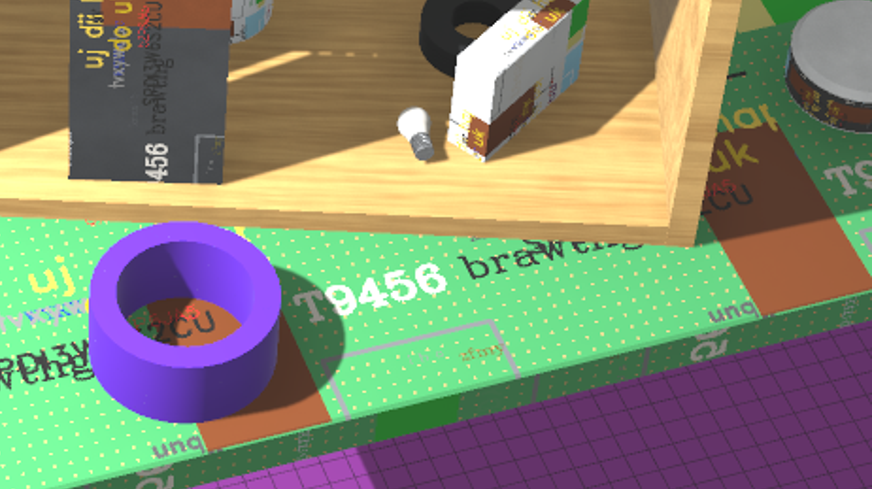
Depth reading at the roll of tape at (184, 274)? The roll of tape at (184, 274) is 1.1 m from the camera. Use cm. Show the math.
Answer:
Depth ≈ 110.0 cm (from the question)
There's nothing to calculate: the depth is 110.0 cm.
